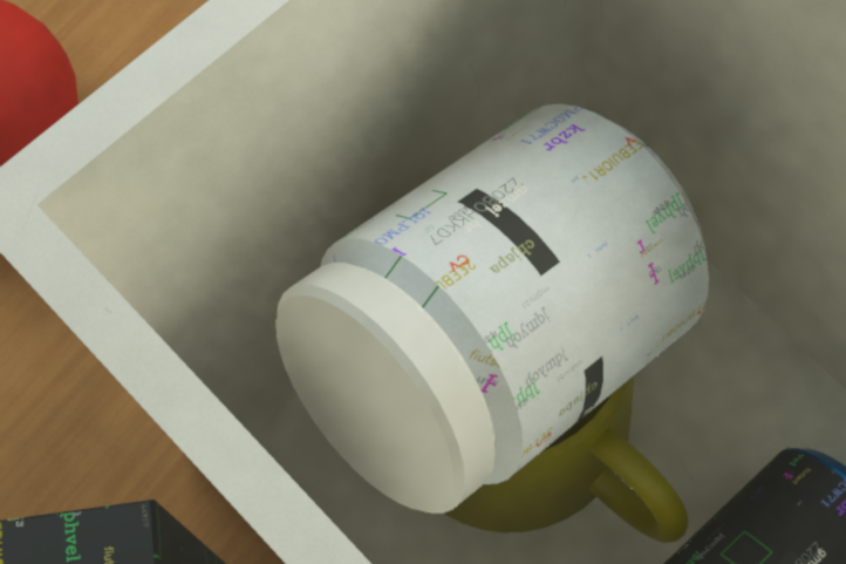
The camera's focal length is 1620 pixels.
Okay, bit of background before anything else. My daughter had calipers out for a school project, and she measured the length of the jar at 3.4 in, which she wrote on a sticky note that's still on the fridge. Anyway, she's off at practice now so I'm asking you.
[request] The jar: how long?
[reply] 3.4 in
